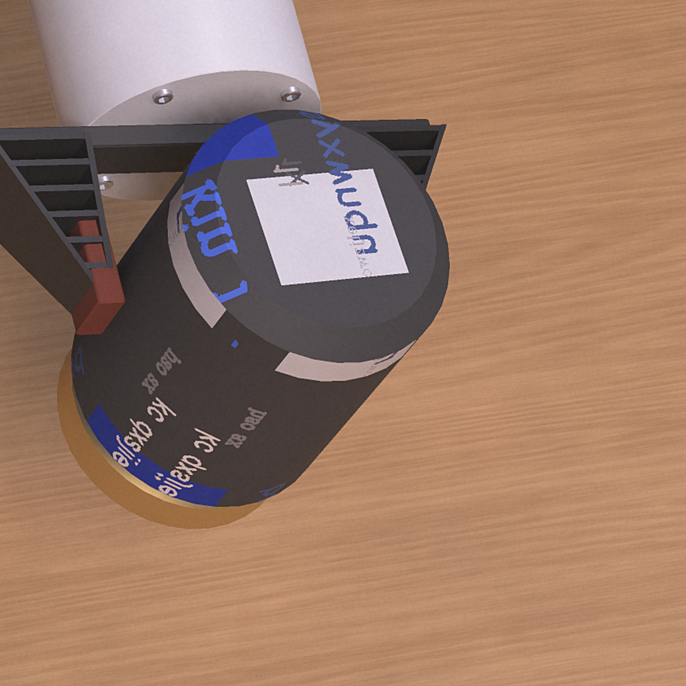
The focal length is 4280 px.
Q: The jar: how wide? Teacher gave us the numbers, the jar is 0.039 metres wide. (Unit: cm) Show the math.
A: Real size ≈ 3.9 cm (given)
Answer: 3.9 cm
